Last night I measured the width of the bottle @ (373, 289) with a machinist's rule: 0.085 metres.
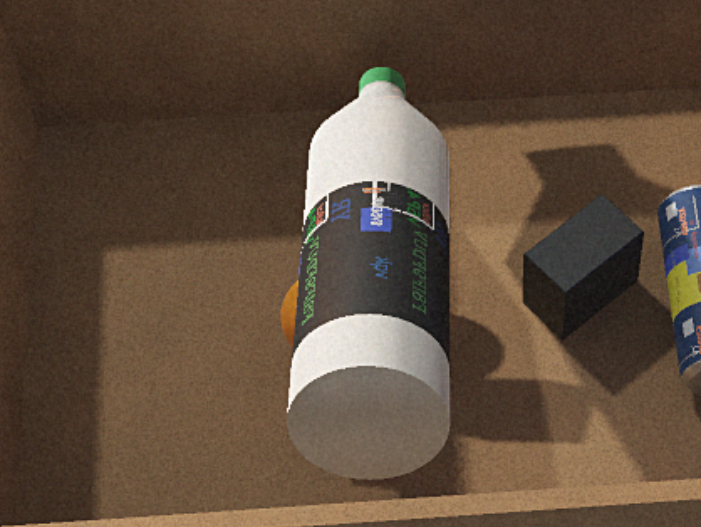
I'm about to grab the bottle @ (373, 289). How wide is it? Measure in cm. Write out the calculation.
Real size = 8.5 cm (given)
So the width is 8.5 cm.
